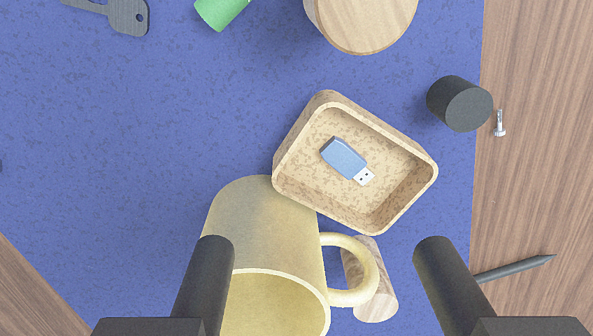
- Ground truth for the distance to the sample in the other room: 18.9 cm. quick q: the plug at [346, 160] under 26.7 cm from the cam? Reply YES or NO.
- YES
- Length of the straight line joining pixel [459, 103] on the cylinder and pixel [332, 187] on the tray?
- ~10 cm
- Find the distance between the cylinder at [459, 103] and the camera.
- ~17.6 cm
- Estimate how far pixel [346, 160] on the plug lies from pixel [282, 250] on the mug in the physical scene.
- ~7.8 cm
